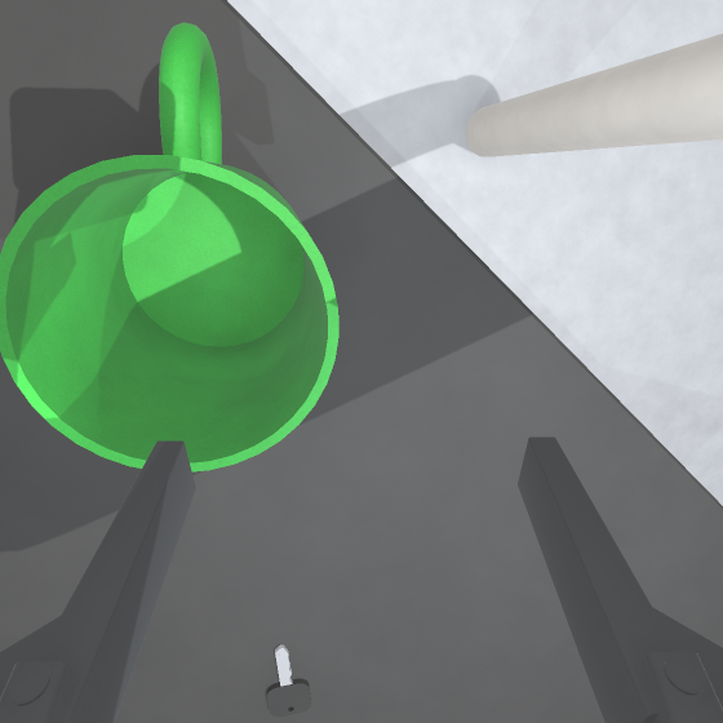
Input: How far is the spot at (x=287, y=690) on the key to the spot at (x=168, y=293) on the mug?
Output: Somewhere around 27 centimeters.
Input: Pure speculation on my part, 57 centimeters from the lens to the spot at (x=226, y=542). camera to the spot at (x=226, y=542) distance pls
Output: Somewhere near 29 centimeters.
